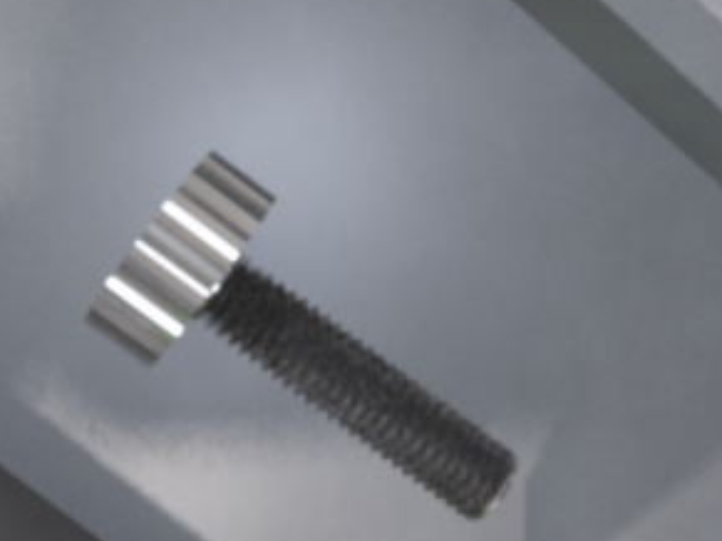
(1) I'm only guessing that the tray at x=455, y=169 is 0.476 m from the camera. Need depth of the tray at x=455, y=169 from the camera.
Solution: 0.15 m.
